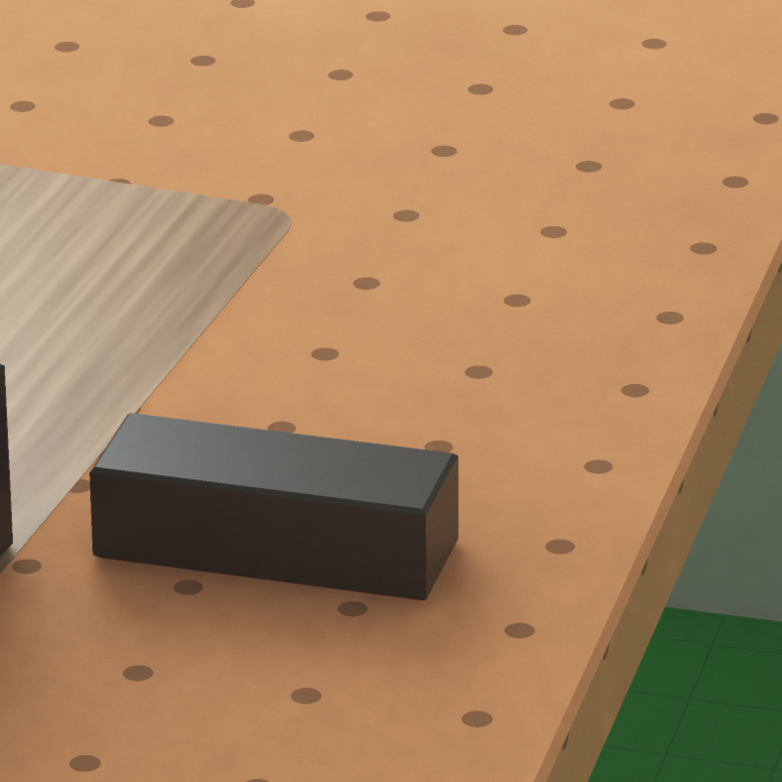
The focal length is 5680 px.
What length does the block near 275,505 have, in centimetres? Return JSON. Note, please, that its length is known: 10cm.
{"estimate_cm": 10}

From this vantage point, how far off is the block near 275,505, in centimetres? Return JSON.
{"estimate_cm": 152}

